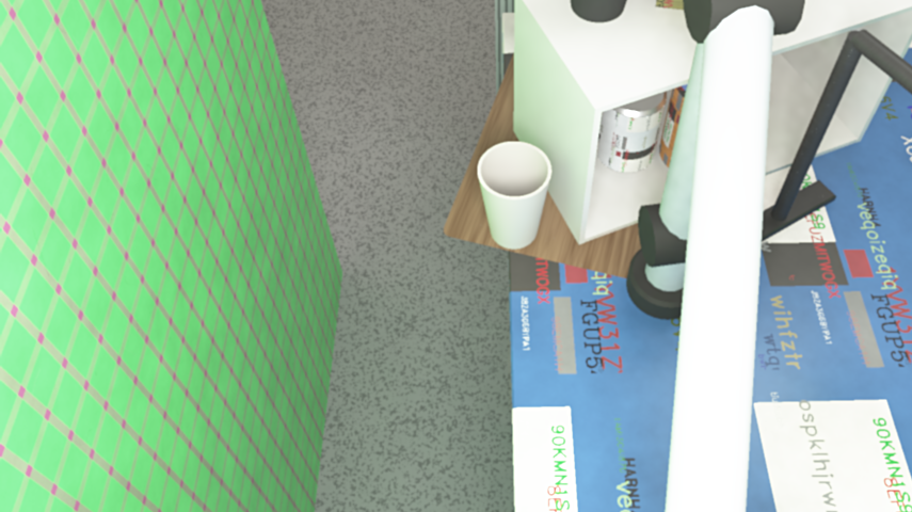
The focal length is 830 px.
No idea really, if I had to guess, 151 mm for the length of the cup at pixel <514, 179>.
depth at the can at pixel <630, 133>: 956 mm
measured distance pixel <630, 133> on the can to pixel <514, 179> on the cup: 145 mm
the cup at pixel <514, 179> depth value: 948 mm
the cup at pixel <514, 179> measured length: 123 mm
